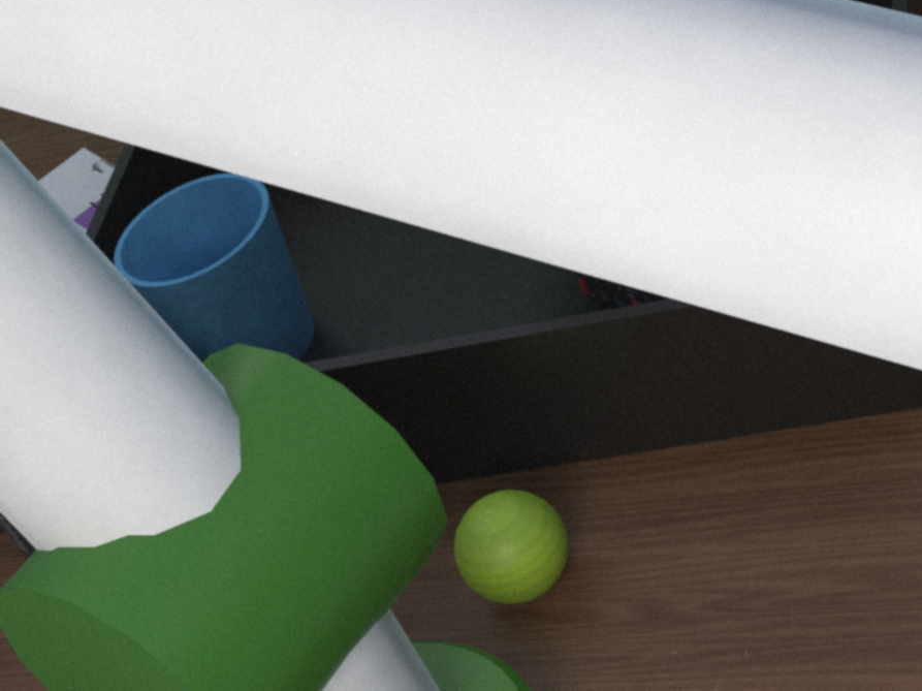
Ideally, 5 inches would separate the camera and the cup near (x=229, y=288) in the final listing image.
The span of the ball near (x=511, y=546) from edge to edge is 2 inches.
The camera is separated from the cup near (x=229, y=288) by 46 inches.
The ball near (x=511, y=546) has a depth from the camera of 40 inches.
